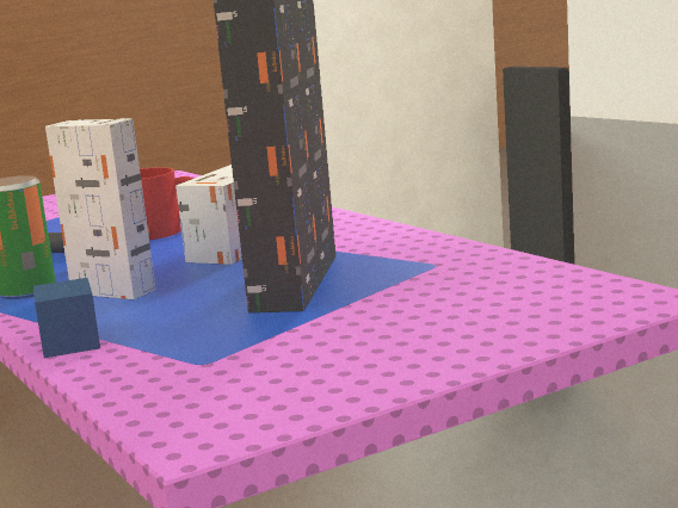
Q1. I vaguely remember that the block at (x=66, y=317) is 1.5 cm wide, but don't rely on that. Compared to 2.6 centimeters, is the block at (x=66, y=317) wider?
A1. yes

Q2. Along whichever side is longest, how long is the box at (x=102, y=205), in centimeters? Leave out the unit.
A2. 18.3

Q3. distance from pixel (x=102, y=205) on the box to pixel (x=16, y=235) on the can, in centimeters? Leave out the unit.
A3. 10.8

